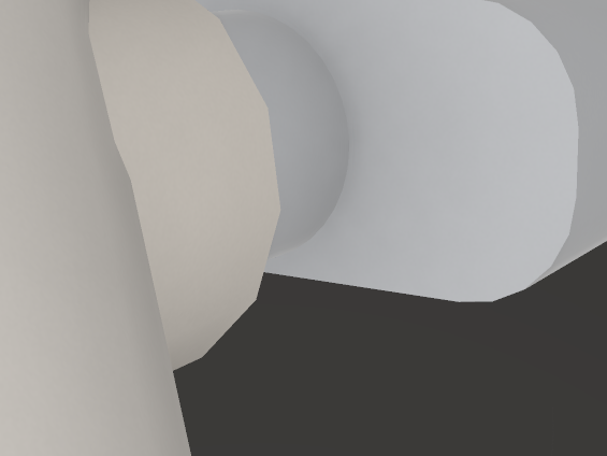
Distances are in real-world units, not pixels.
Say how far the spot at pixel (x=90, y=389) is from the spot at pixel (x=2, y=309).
13mm

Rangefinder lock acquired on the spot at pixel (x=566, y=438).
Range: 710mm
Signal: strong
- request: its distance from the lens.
710mm

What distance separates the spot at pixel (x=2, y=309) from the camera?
131mm

